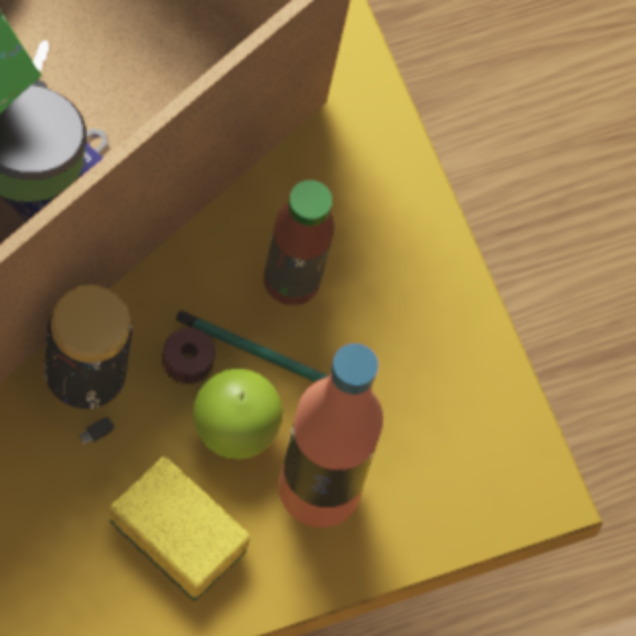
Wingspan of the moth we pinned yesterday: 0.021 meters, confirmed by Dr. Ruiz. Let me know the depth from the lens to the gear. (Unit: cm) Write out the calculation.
Actual size ≈ 3.8 cm
Opposite edges: (162, 356), (214, 356)
Size in the image = 214 − 162 = 52 px
Focal length ≈ 3430 px
Depth = focal length × actual size / size in the image = 3430 × 3.8 / 52 = 250.7 cm
